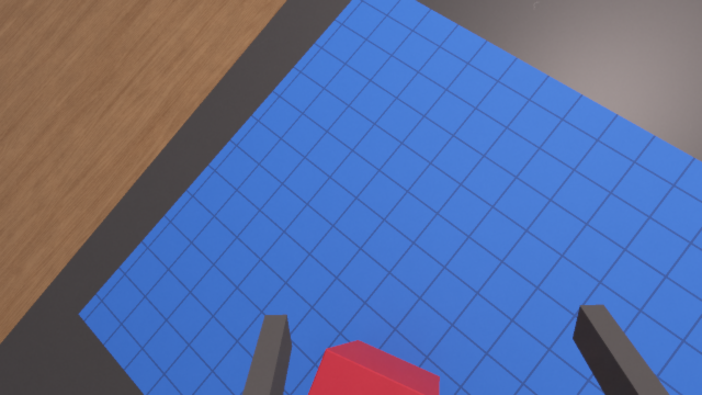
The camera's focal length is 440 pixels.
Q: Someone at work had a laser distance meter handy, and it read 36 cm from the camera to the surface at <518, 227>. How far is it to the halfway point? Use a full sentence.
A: Going by the figure you gave, it's 18 cm.
